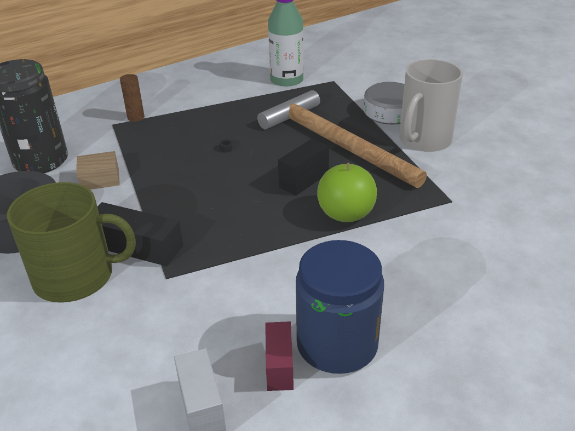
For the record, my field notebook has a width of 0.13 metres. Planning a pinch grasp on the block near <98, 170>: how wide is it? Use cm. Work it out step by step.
Distance from the camera ≈ 88.6 cm
Edge pixels: (77, 173), (118, 168)
Apparent span = √((118 − 77)² + (173 − 168)²) = 41 px
Focal length ≈ 650 px
Physical span = distance from the camera × apparent span / focal length = 88.6 × 41 / 650 = 5.6 cm
